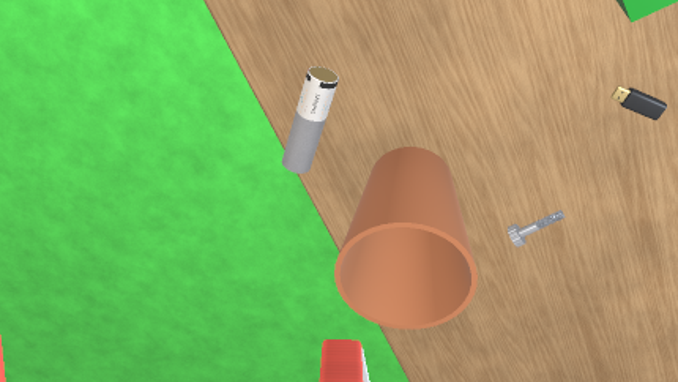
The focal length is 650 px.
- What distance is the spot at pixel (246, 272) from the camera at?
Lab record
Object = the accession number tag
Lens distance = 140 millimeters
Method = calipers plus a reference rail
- about 1704 millimeters
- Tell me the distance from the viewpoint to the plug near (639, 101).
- about 353 millimeters
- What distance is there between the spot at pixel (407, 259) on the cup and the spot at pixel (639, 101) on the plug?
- about 159 millimeters
